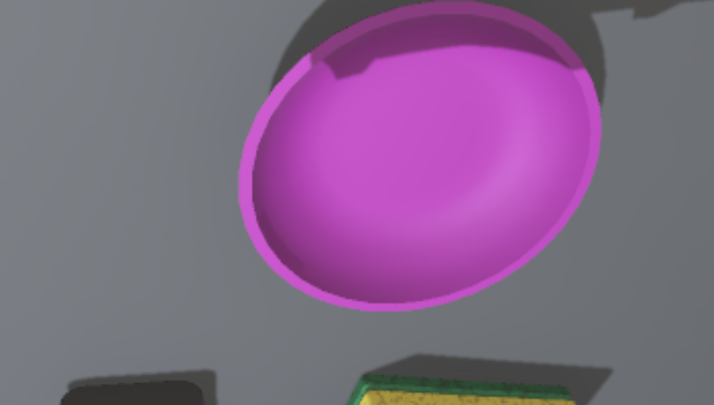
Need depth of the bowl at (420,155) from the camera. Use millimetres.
Around 204 mm.

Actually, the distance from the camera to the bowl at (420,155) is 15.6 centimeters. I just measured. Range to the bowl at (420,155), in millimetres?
The depth is 156 mm.

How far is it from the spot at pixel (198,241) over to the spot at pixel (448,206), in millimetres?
52 mm

